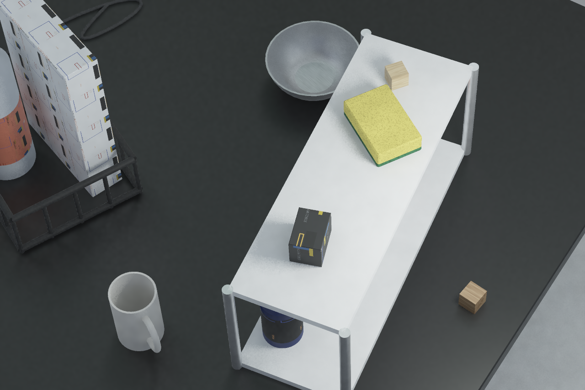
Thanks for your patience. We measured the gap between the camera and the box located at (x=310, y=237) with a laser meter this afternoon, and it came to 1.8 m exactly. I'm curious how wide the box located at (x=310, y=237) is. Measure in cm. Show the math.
Distance ~ 180.0 cm (from the question)
Edges: (291, 232), (328, 241)
Span in the image = sqrt((328 - 291)**2 + (241 - 232)**2) = 38 px
Focal length ~ 1630 px
True span = distance * span in the image / focal length = 180.0 * 38 / 1630 = 4.2 cm
